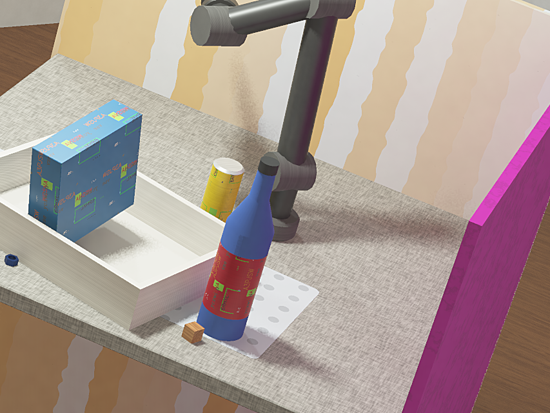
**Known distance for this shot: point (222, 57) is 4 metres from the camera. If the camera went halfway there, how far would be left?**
2 metres.

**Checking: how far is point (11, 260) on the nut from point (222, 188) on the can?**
0.36 metres.

